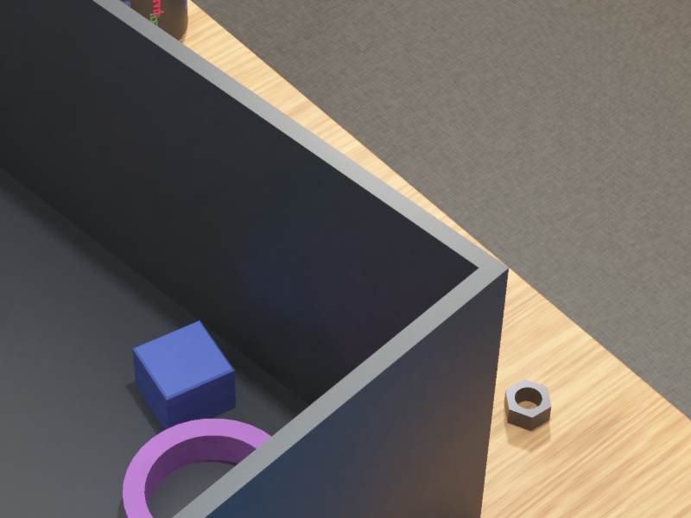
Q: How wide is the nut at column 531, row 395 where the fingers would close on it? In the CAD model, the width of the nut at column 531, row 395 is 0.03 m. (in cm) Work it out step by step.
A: Real span ≈ 3.0 cm (your figure)
There's nothing to calculate: the width is 3.0 cm.
